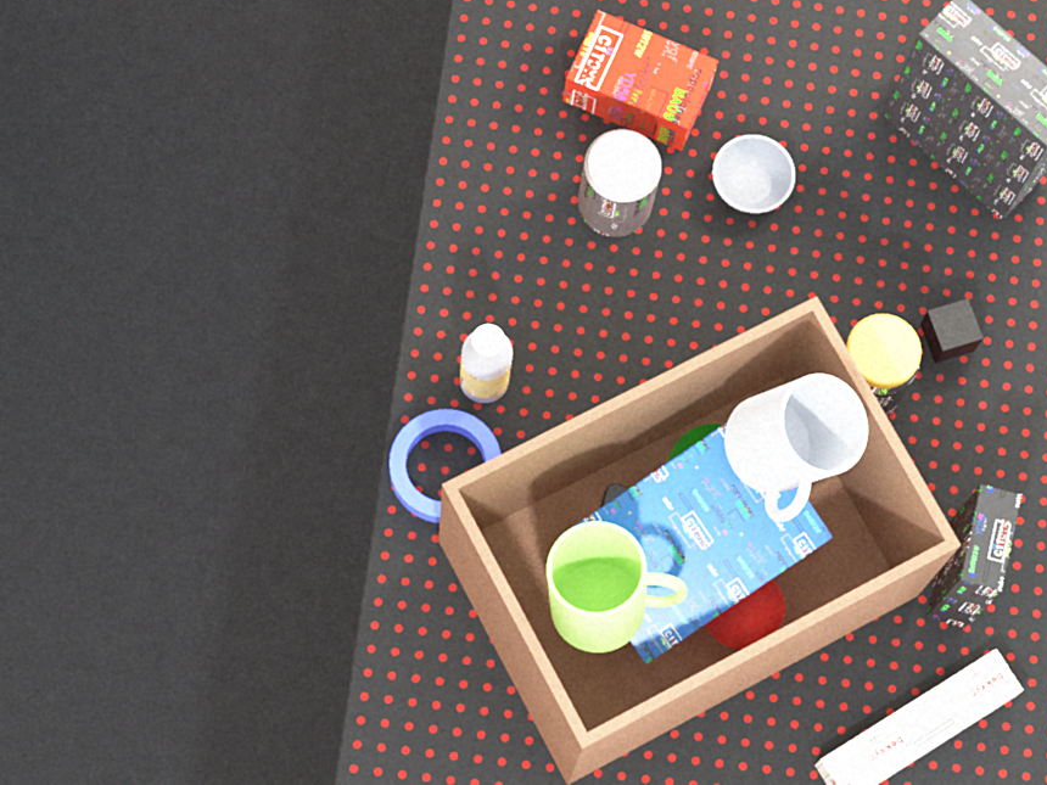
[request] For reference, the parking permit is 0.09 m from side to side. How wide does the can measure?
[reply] 0.07 m
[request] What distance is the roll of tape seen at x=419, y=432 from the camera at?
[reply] 2.61 m
